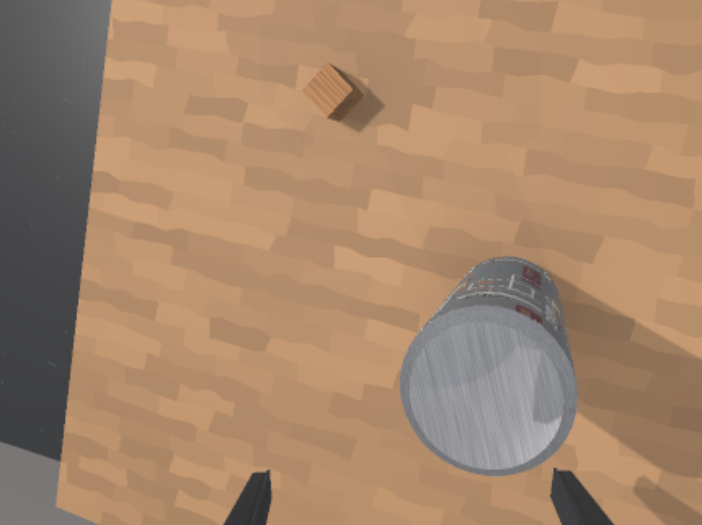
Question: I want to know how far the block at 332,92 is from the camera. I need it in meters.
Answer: I'd say 0.288 m.

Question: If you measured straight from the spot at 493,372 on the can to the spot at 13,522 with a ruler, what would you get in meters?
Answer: ~0.92 m

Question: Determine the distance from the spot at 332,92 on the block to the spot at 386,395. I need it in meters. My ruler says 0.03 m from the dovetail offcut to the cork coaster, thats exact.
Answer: It's about 0.169 m.

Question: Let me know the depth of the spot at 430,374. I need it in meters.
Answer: Somewhere near 0.171 m.

